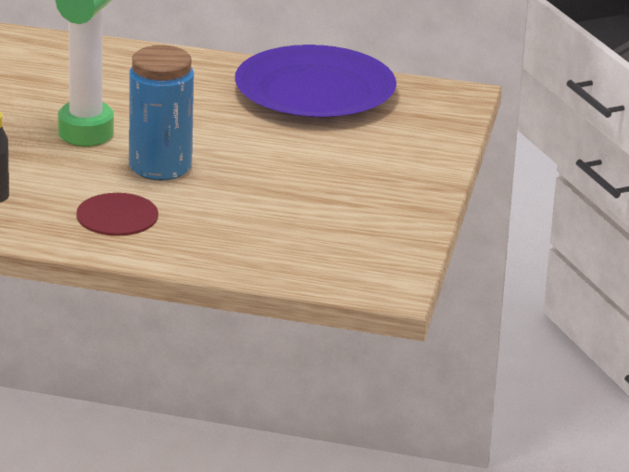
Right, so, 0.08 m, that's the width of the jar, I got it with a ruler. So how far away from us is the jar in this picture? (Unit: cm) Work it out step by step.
True span ≈ 8.0 cm (from the question)
Edges: (129, 112), (193, 112)
Apparent span = 193 − 129 = 64 px
Focal length ≈ 2390 px
Depth = focal length × true span ÷ apparent span = 2390 × 8.0 ÷ 64 = 298.8 cm
